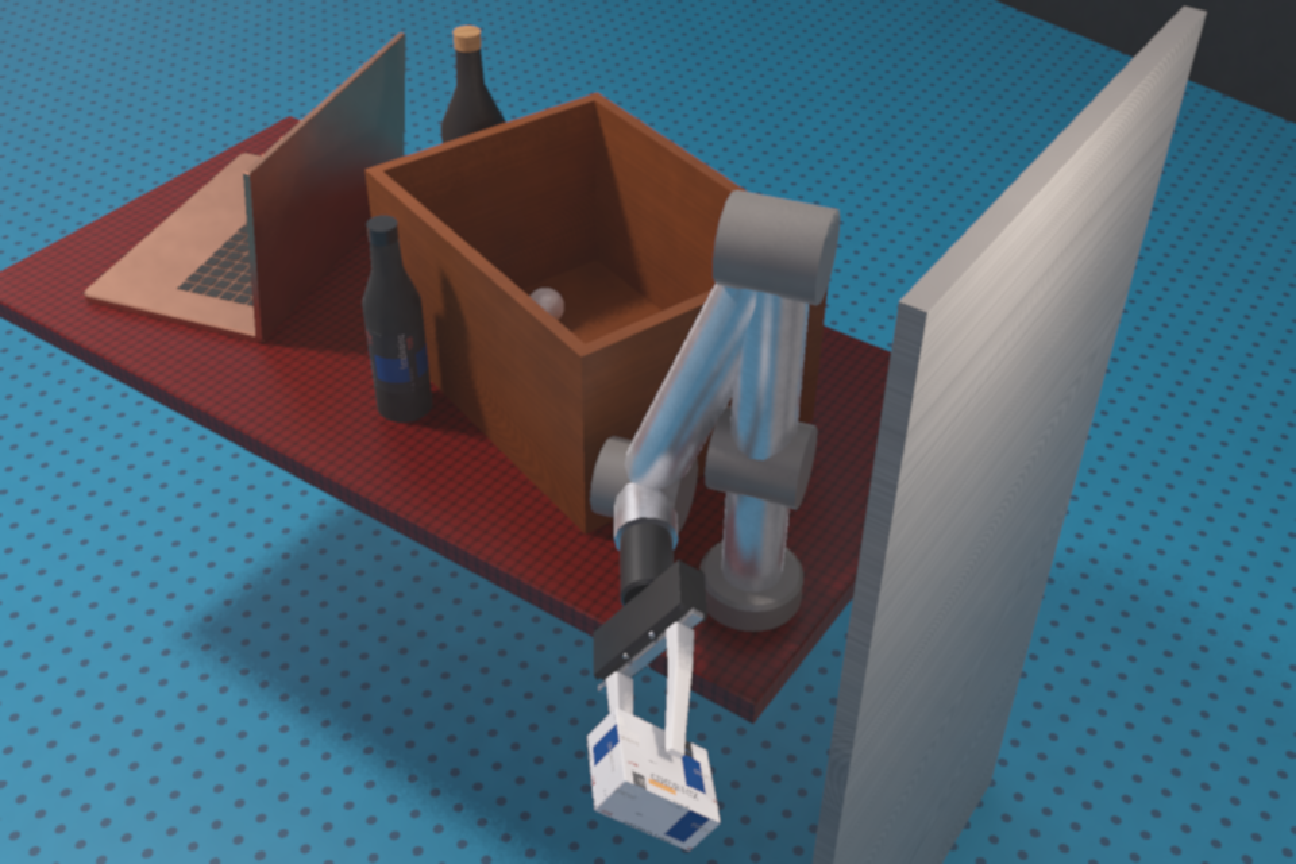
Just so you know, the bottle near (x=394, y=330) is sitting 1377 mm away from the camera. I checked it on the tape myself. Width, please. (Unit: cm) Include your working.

Depth ~ 137.7 cm (from the question)
Opposite edges: (365, 322), (421, 314)
Span in the image = sqrt((421 - 365)**2 + (322 - 314)**2) = 57 px
Focal length ~ 1430 px
Actual span = depth * span in the image / focal length = 137.7 * 57 / 1430 = 5.5 cm
